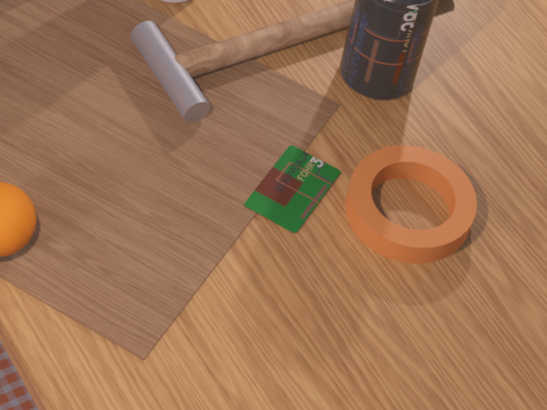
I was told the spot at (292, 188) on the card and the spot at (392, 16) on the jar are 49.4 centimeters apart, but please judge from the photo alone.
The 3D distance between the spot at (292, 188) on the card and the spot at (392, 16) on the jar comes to 17.7 centimeters.
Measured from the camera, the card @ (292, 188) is 129.2 centimeters away.
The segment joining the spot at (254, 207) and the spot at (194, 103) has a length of 11.3 centimeters.
